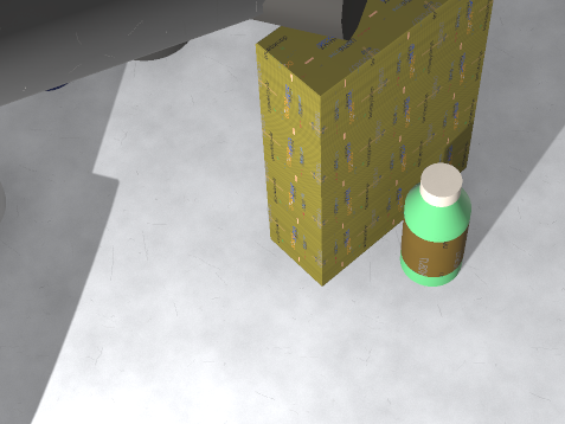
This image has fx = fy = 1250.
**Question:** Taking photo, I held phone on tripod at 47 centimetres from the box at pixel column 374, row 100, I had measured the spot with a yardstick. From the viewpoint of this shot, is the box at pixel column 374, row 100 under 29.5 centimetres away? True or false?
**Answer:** False

